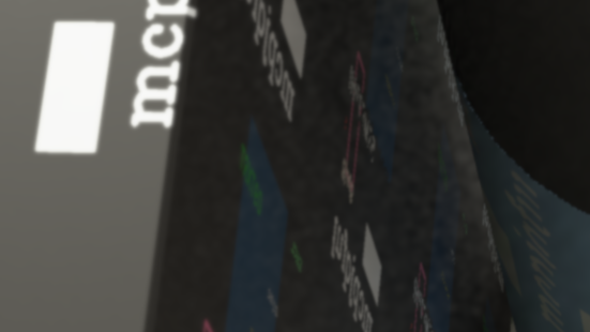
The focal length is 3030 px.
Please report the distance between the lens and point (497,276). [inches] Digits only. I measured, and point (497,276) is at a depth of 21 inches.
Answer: 21
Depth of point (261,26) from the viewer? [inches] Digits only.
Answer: 12.8
